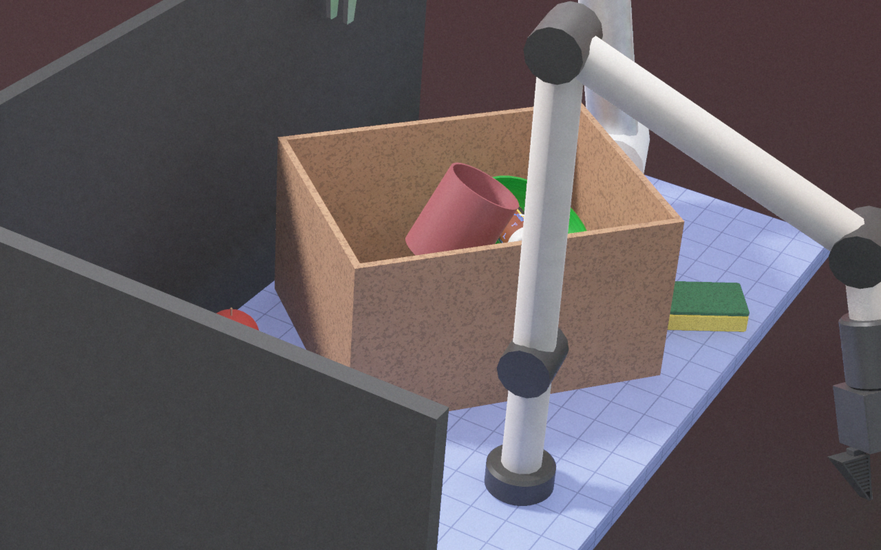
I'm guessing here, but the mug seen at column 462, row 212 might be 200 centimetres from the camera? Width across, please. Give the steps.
Depth ≈ 219.0 cm
Opposite edges: (428, 200), (495, 242)
Span in the image = sqrt((495 - 428)^2 + (242 - 200)^2) = 79 px
Focal length ≈ 1920 px
True span = depth * span in the image / focal length = 219.0 * 79 / 1920 = 9.0 cm
